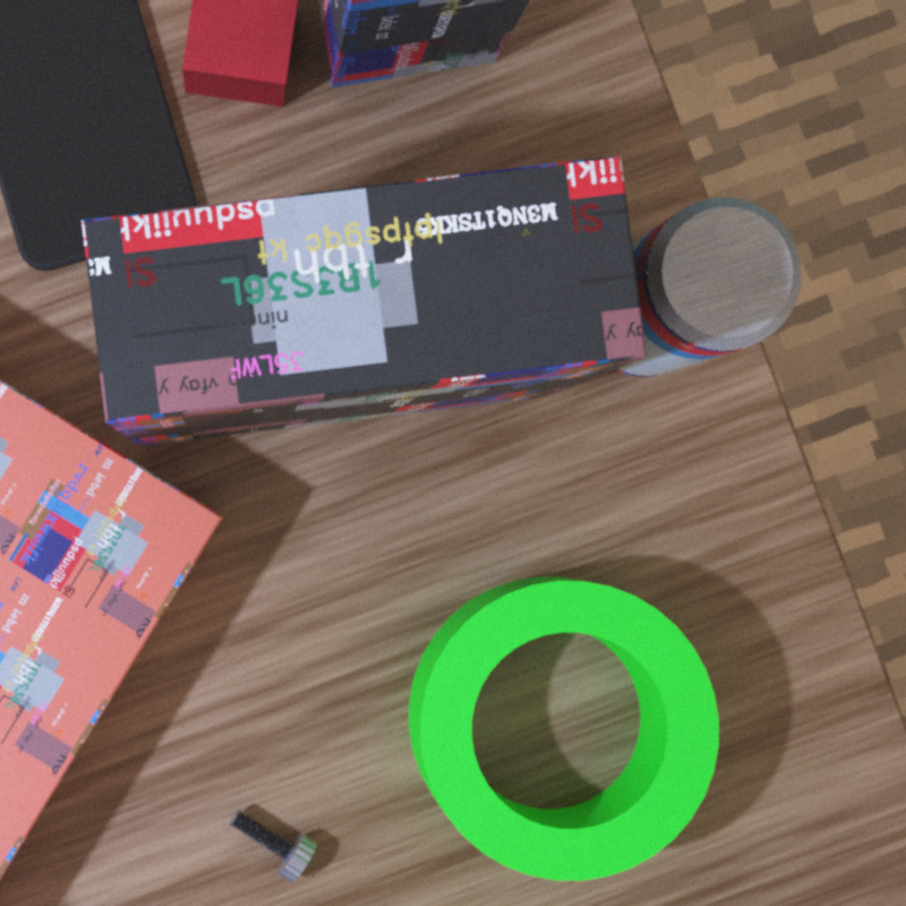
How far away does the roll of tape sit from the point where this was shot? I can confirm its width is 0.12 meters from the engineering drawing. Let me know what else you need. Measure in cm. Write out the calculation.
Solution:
Physical span = 12.0 cm, as given
Opposite edges: (410, 699), (715, 759)
Apparent span = sqrt((715 - 410)**2 + (759 - 699)**2) = 311 px
Focal length ~ 1850 px
Depth = focal length * physical span / apparent span = 1850 * 12.0 / 311 = 71.4 cm
